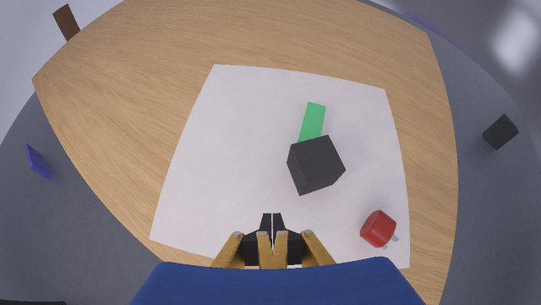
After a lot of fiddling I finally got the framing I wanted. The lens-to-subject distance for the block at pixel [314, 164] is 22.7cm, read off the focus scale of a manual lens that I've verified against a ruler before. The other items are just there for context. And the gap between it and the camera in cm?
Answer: 22.7cm
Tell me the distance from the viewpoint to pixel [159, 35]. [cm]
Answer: 47.2cm
